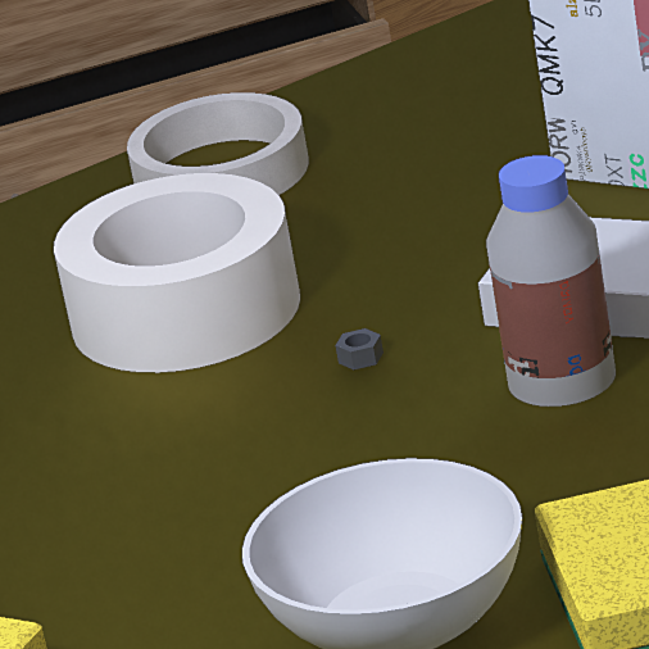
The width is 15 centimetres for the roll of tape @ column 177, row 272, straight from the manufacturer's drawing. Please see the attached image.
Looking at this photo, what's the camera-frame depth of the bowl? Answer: 218 centimetres.
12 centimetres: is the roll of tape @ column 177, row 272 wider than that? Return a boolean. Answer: True
